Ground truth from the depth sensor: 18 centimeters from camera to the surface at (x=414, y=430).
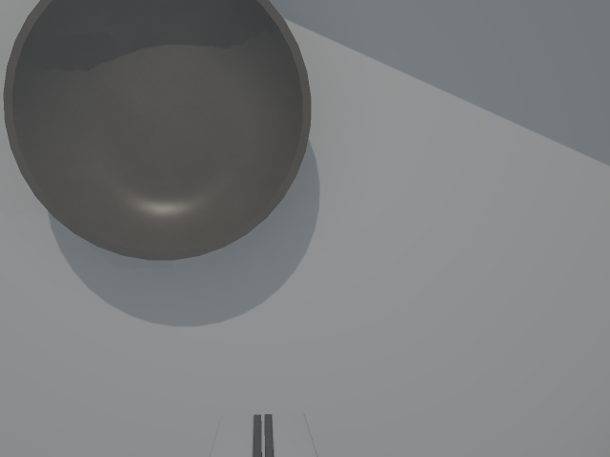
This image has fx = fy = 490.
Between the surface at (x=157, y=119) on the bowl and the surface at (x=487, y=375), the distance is 14 centimeters.
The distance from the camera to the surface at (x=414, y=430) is 18 centimeters.
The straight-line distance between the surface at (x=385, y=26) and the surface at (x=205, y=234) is 9 centimeters.
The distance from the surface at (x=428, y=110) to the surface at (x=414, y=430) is 11 centimeters.
